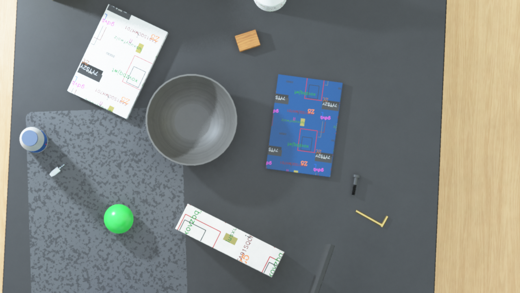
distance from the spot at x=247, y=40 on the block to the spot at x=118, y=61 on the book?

0.25 metres

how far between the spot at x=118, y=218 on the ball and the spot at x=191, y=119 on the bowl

0.24 metres

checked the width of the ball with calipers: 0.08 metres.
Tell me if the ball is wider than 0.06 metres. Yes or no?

yes

